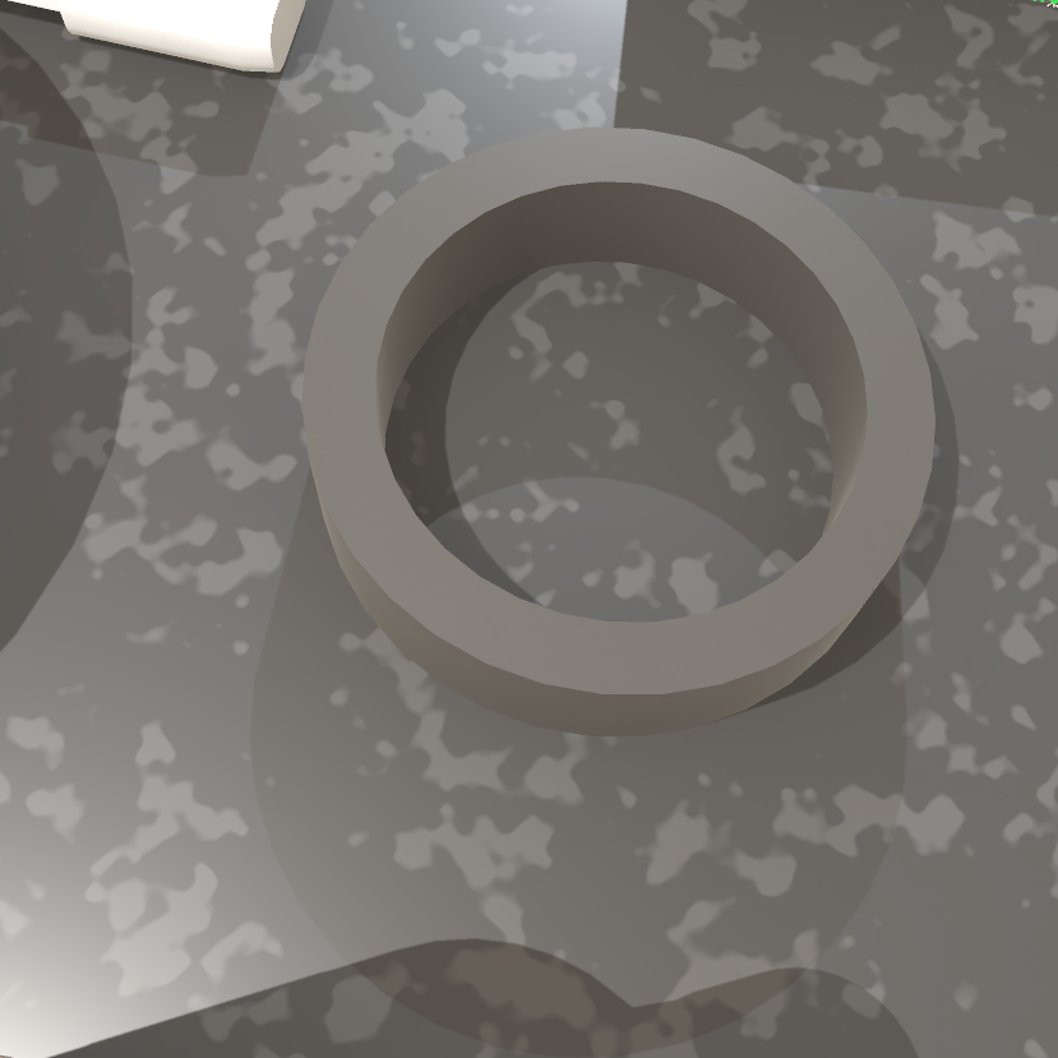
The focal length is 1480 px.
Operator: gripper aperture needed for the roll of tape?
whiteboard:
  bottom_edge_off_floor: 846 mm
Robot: 97 mm
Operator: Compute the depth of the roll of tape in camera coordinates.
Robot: 253 mm
